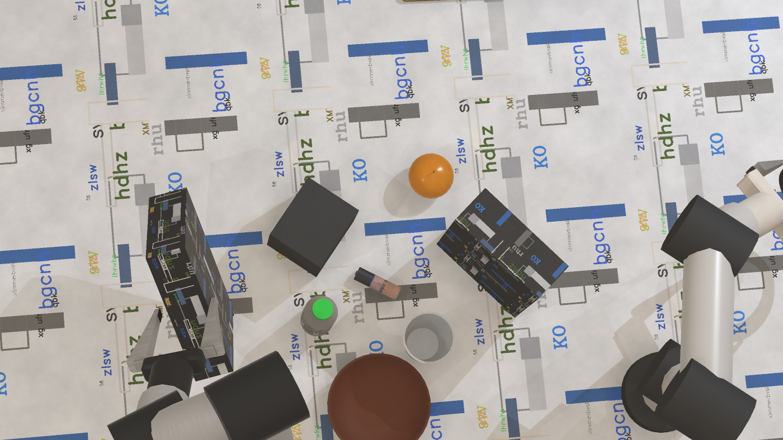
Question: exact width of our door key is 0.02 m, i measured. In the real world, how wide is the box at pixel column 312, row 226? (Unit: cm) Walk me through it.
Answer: Distance from the camera ≈ 306.3 cm
Edge pixels: (286, 210), (338, 244)
Apparent size = √((338 − 286)² + (244 − 210)²) = 62 px
Focal length ≈ 2090 px
True size = distance from the camera × apparent size ÷ focal length = 306.3 × 62 ÷ 2090 = 9.1 cm
